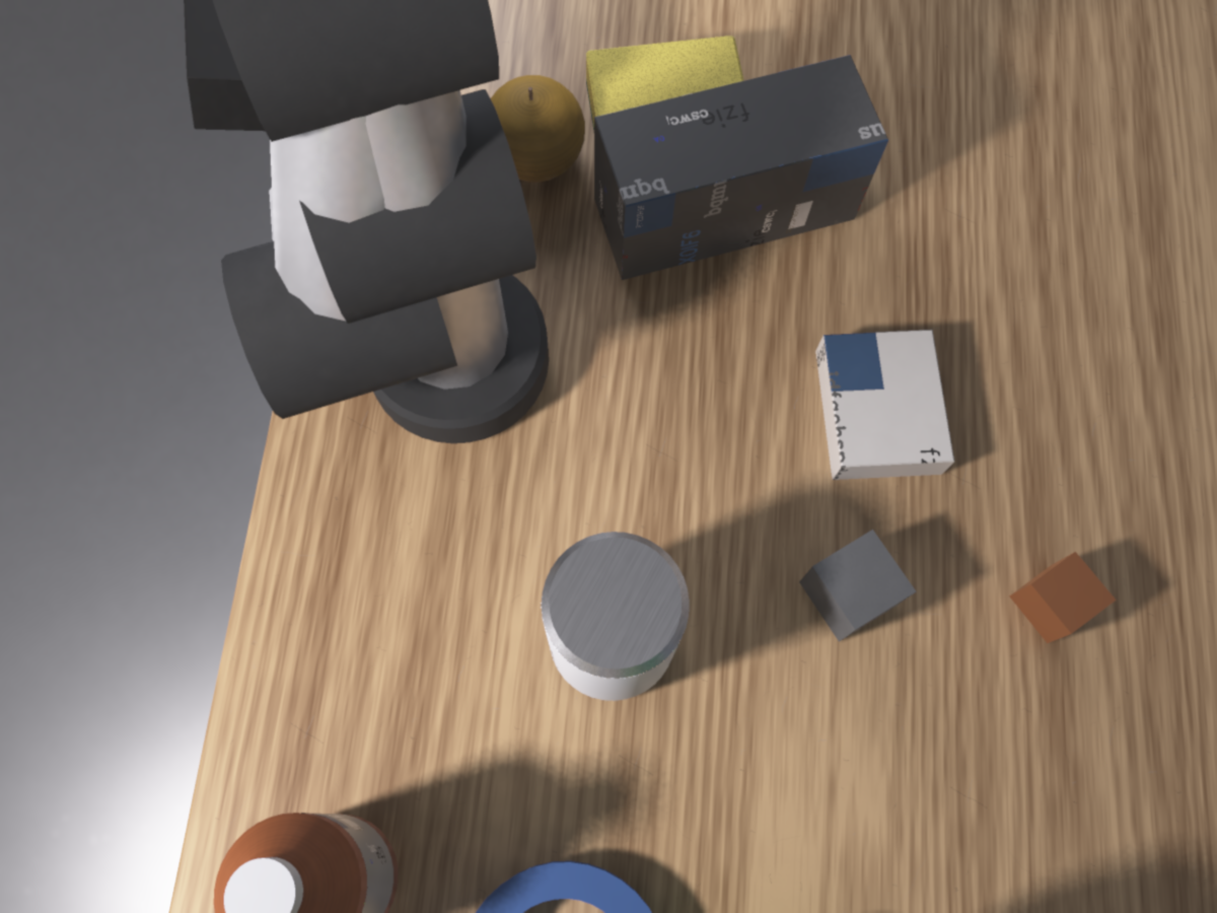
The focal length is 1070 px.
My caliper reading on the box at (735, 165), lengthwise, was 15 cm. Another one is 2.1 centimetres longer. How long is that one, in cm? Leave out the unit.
17.1
